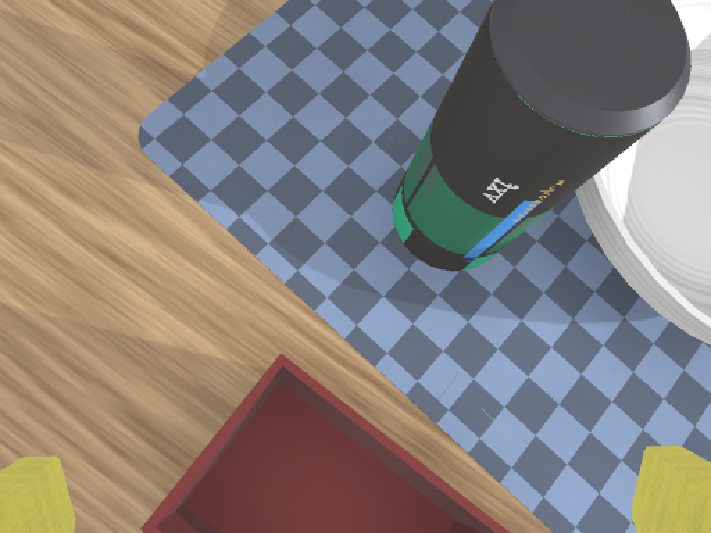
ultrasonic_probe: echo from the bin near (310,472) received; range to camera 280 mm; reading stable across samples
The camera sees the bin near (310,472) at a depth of 280 mm.
